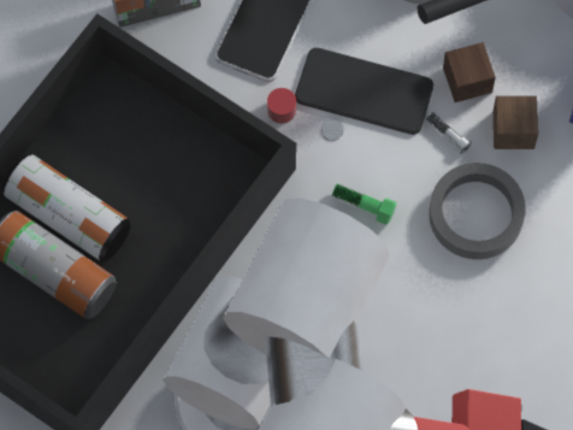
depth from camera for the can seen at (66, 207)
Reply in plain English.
Its depth is about 8.1 feet.
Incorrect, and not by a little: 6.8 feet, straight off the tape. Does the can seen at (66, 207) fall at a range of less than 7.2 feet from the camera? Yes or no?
Yes.
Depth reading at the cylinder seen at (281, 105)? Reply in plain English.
Depth: 7 feet.
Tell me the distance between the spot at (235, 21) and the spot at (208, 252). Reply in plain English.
Straight line: 0.8 feet.
